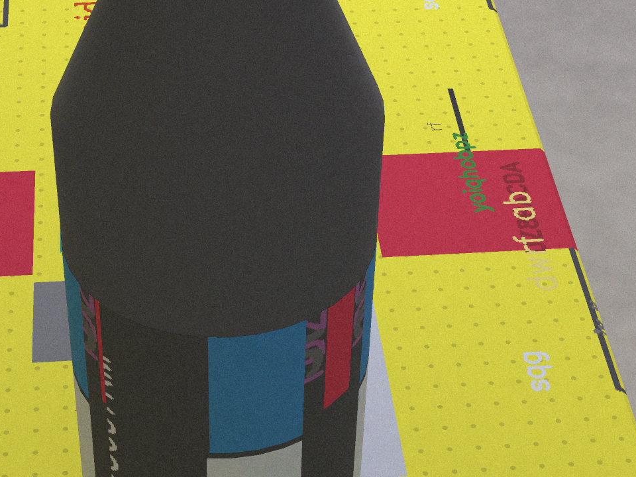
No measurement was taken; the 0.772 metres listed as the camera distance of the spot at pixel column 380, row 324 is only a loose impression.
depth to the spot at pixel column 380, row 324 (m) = 0.605
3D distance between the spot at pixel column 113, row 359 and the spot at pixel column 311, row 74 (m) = 0.088
